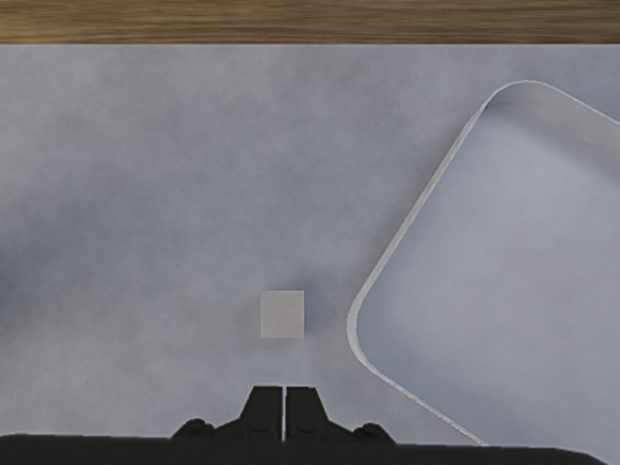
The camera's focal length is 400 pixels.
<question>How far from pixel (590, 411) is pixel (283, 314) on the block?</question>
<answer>approx. 28.9 cm</answer>
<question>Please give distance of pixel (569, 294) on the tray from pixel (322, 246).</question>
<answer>approx. 23.6 cm</answer>
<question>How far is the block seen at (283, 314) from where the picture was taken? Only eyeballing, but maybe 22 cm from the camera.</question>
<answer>approx. 35.3 cm</answer>
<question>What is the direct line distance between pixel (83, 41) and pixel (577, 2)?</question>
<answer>approx. 88.8 cm</answer>
